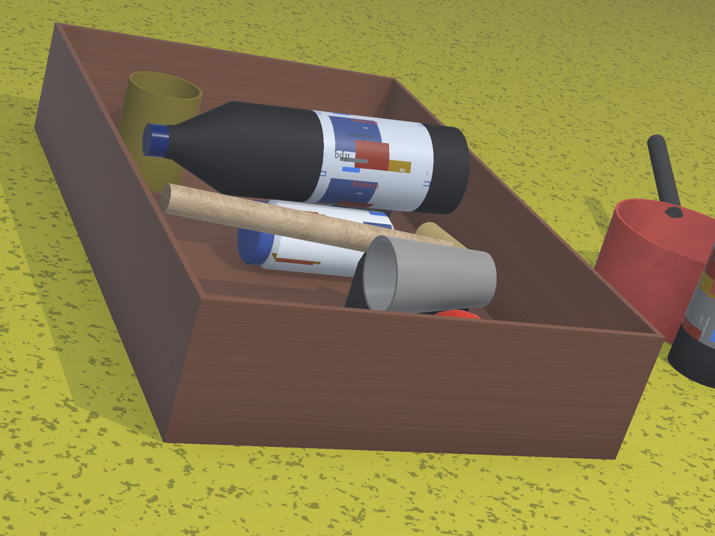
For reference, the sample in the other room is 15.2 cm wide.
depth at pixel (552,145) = 200.8 cm.
